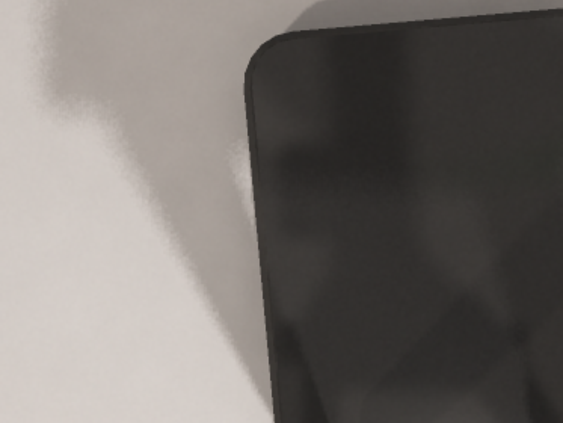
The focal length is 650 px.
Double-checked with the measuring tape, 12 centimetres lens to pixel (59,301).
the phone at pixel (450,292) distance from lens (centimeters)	11
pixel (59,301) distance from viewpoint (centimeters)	12
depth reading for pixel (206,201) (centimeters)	12
